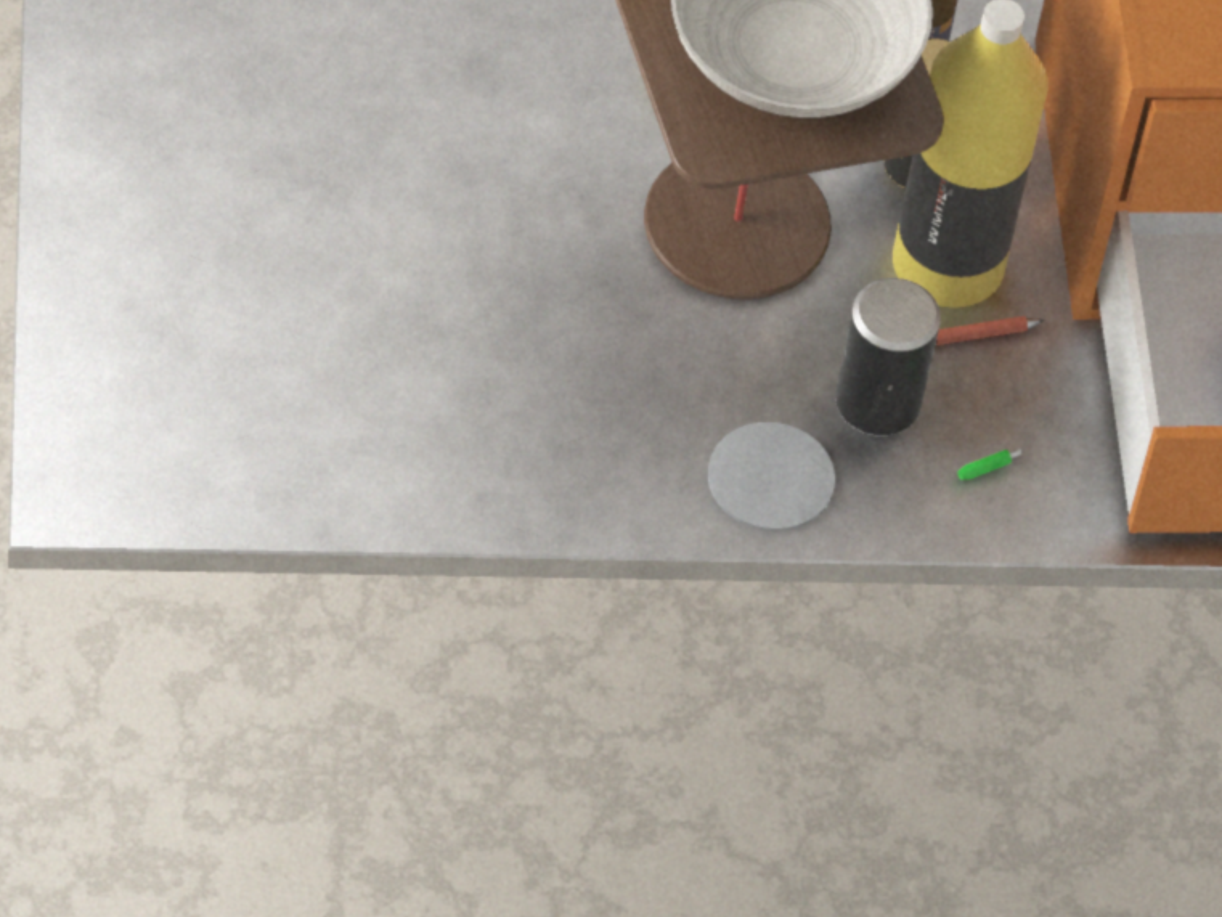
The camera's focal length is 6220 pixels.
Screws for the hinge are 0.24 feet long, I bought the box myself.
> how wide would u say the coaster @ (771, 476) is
0.3 feet
